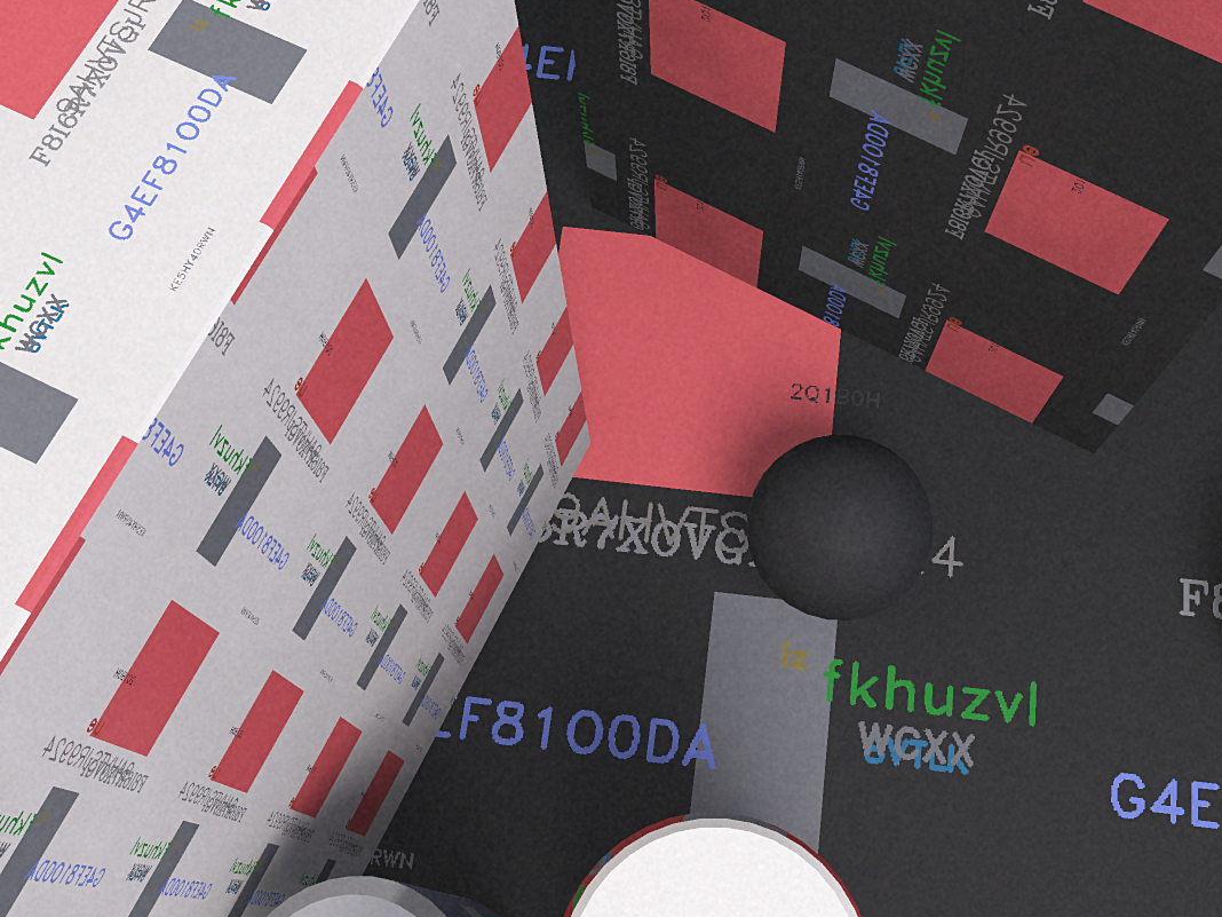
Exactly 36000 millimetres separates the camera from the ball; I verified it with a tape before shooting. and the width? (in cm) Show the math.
36000 millimetres can't be right, so I'll go by the picture.
Distance from the camera ≈ 44.2 cm
Edges: (747, 527), (931, 527)
Apparent size = 931 - 747 = 184 px
Focal length ≈ 1480 px
True size = distance from the camera * apparent size / focal length = 44.2 * 184 / 1480 = 5.5 cm
